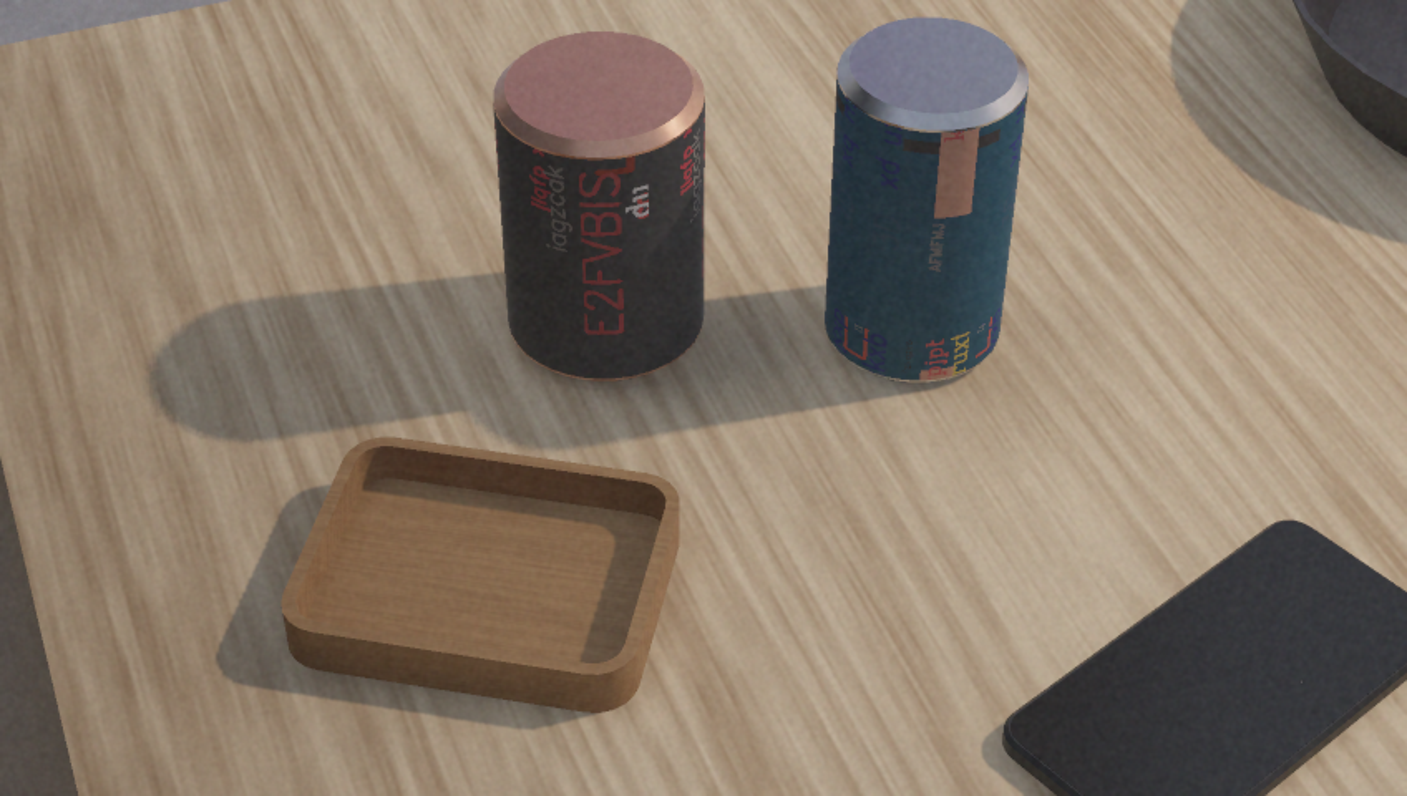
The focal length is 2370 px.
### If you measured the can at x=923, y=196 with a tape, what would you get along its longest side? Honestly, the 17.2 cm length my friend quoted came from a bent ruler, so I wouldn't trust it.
Along its longest axis, the can at x=923, y=196 measures 13.3 cm.

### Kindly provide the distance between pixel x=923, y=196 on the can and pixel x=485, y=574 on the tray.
Measured in 3D, the distance from pixel x=923, y=196 on the can to pixel x=485, y=574 on the tray is 19.7 cm.

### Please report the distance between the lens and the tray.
In camera coordinates, the tray has a depth of 80.2 cm.

